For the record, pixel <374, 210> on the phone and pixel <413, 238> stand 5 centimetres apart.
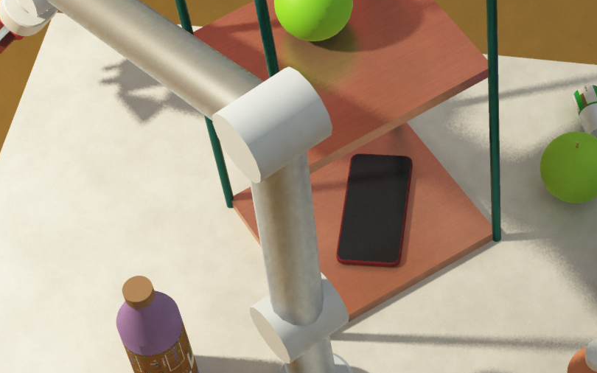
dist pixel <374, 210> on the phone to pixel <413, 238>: 5 centimetres.
